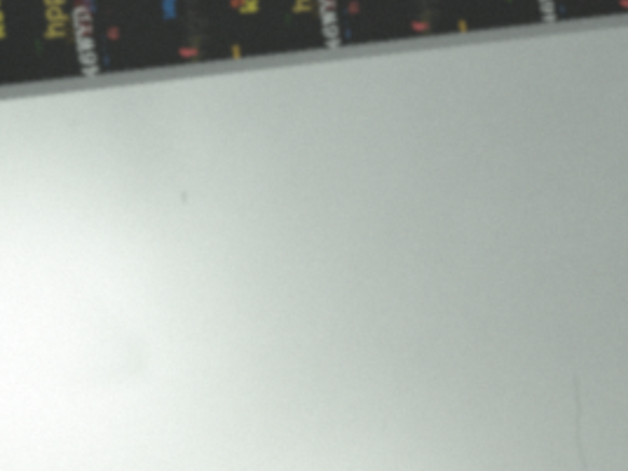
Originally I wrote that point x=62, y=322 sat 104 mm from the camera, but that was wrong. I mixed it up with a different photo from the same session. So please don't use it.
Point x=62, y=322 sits 124 mm from the camera.
